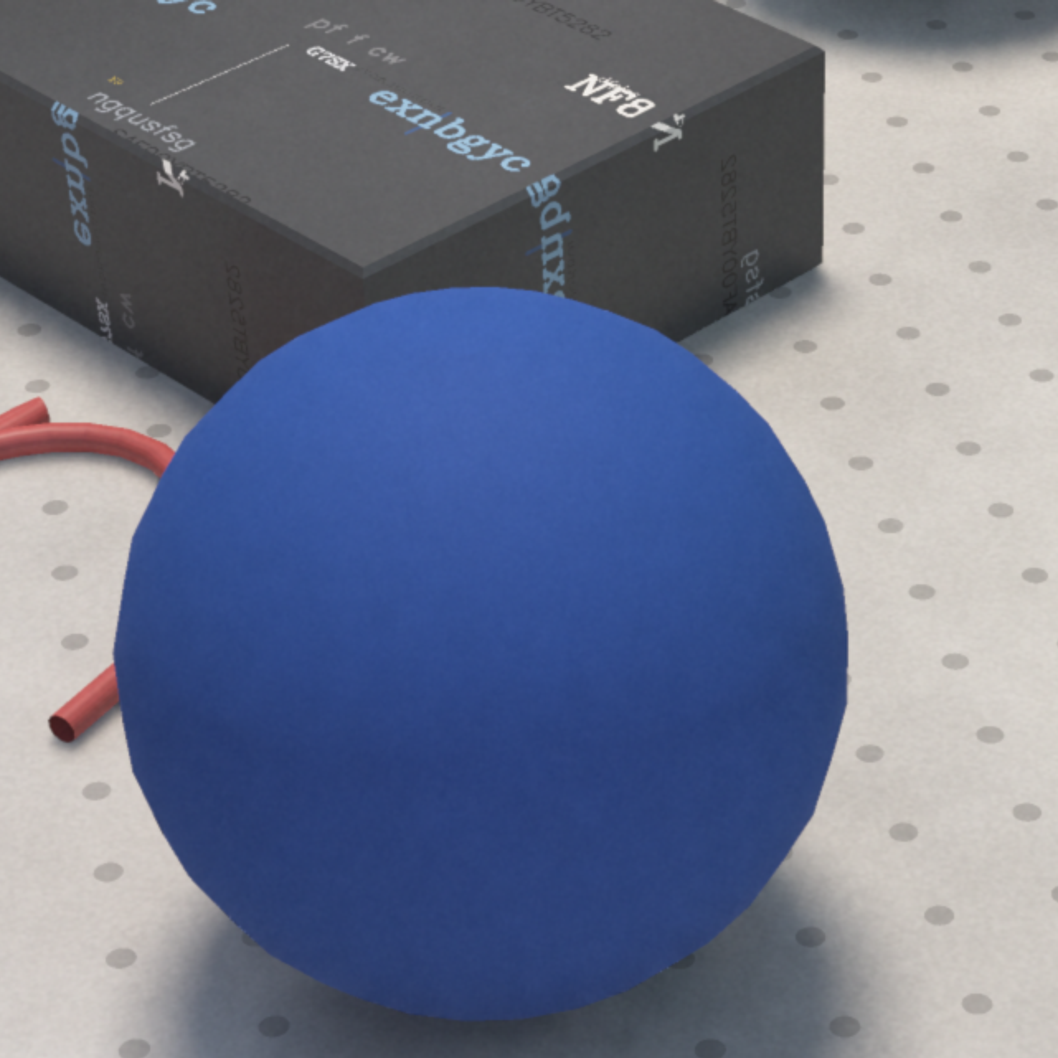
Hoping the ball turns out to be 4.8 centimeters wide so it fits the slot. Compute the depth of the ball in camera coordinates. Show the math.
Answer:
True span ≈ 6.4 cm
Opposite edges: (224, 913), (741, 396)
Span in pixels = sqrt((741 - 224)^2 + (913 - 396)^2) = 731 px
Focal length ≈ 3480 px
Depth = focal length * true span / span in pixels = 3480 * 6.4 / 731 = 30.5 cm
